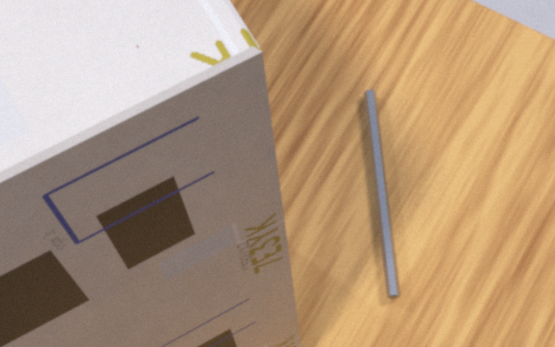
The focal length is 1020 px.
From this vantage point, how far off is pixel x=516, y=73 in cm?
30.7 centimetres.
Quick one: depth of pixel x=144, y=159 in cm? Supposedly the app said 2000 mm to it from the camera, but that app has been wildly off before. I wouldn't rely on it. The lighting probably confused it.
13.1 centimetres.
